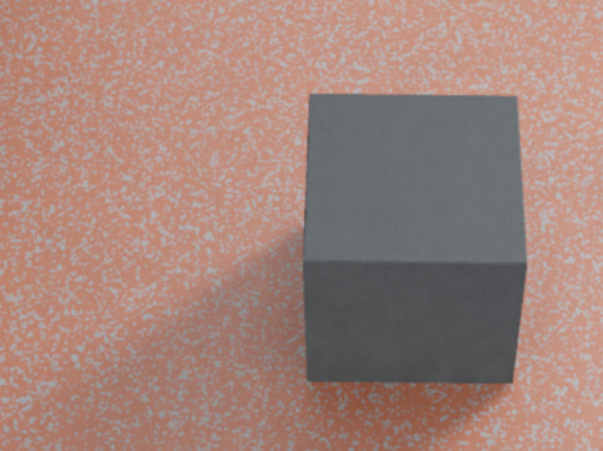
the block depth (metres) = 0.43
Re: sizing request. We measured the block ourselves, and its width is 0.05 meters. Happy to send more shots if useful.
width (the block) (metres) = 0.05
